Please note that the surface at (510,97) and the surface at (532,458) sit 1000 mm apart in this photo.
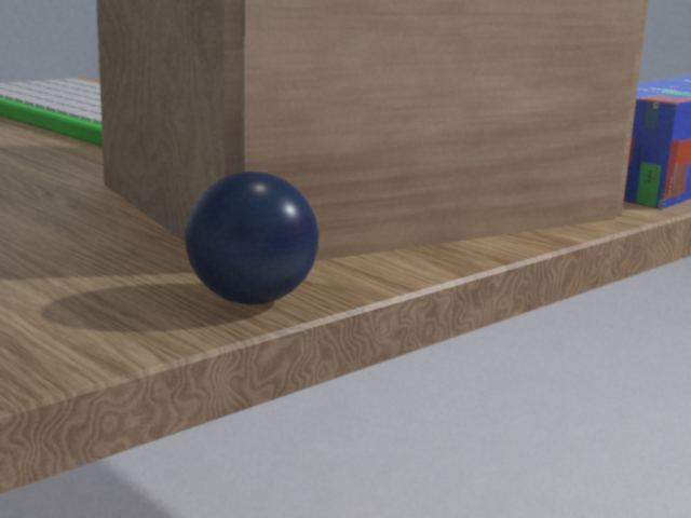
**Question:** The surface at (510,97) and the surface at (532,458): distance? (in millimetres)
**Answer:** 1000 mm

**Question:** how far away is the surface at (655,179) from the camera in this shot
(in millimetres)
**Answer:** 449 mm

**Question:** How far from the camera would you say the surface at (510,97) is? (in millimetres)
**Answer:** 380 mm

